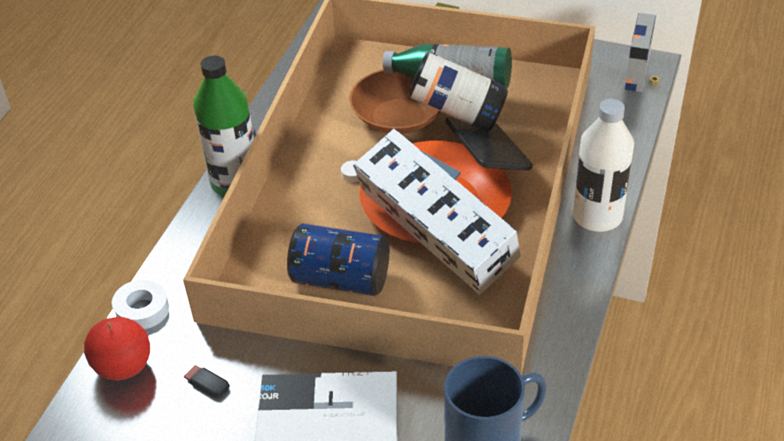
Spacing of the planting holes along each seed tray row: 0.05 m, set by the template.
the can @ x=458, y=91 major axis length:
0.12 m
